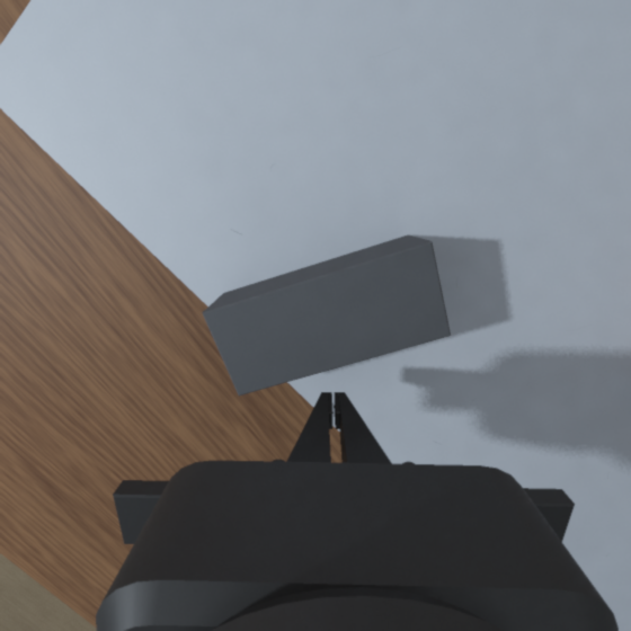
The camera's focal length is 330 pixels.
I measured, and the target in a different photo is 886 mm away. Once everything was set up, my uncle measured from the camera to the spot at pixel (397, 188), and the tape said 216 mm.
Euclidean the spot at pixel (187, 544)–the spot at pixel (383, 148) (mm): 220
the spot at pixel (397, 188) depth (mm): 216
